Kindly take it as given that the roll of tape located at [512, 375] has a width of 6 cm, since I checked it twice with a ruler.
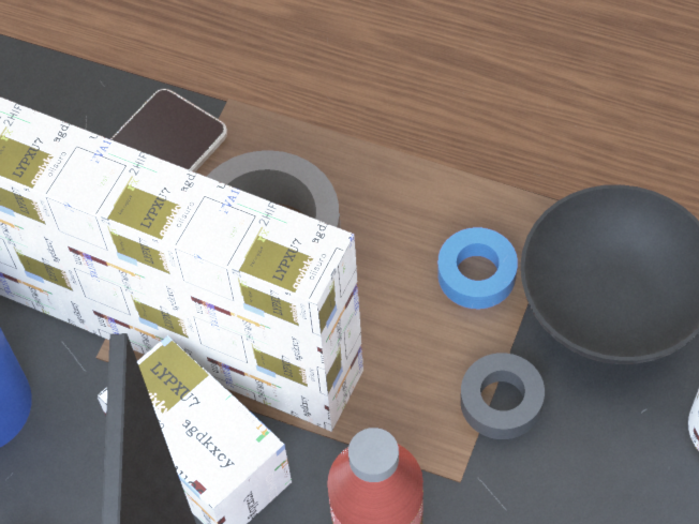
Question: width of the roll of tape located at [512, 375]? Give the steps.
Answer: True size = 6.0 cm (as stated)
So the width is 6.0 cm.
